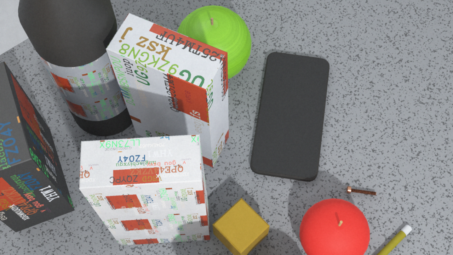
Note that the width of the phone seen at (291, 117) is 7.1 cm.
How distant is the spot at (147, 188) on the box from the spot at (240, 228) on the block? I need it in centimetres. roughly 15.1 cm
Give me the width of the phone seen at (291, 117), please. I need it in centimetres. 7.1 cm
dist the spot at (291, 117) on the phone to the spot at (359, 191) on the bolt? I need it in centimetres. roughly 10.7 cm
